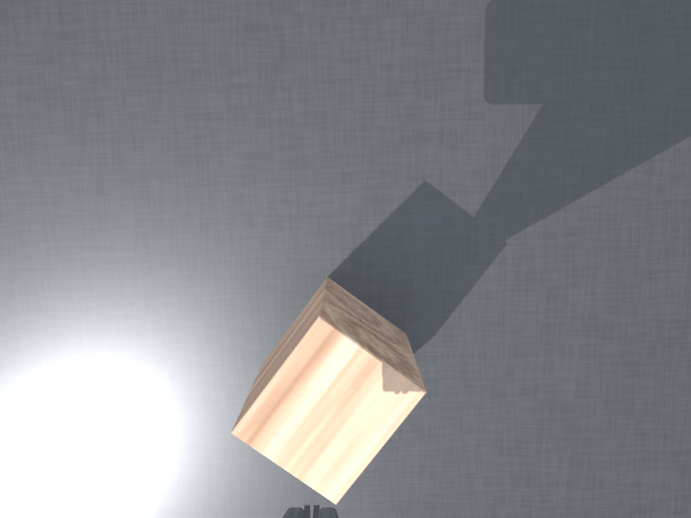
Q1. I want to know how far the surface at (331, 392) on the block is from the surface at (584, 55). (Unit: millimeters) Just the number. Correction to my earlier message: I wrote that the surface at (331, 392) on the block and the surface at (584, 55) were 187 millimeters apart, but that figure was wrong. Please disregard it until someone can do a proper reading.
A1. 161

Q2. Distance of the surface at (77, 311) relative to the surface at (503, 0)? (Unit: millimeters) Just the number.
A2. 211

